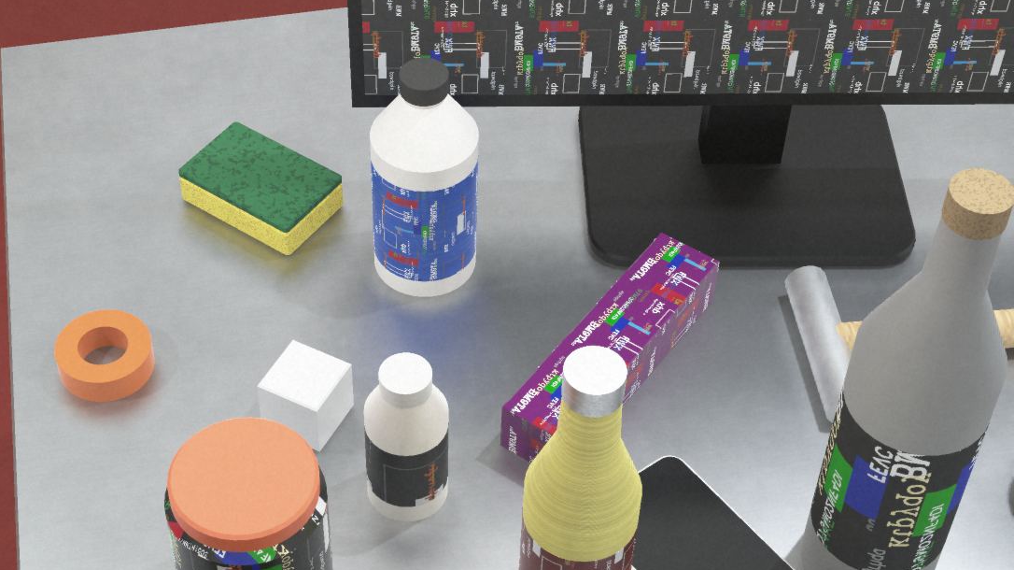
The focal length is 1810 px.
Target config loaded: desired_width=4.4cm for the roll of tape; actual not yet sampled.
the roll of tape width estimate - 6cm
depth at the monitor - 117.5cm
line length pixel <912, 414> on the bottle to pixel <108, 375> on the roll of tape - 49.5cm
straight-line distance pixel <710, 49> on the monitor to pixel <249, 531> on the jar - 45.9cm
